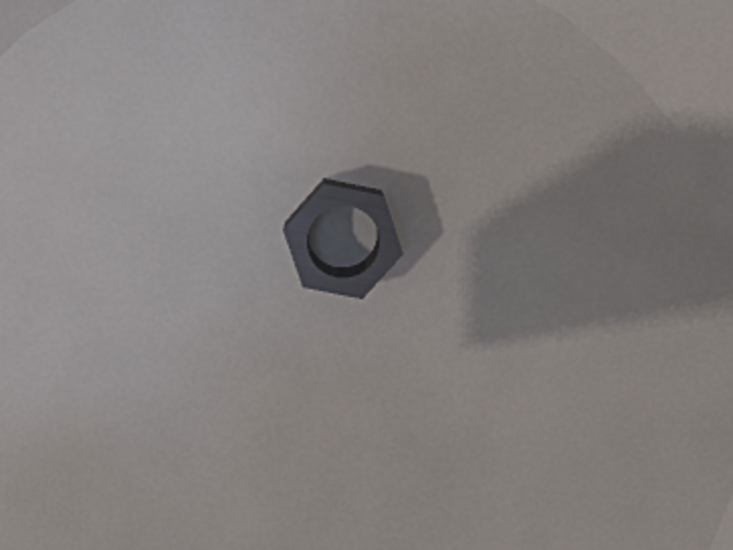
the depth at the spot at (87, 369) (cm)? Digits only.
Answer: 16.7
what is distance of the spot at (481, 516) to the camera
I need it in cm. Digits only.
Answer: 17.5
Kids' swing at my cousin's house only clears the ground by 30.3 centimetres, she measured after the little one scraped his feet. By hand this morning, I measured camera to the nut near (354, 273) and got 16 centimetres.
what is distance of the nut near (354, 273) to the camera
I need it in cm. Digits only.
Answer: 16
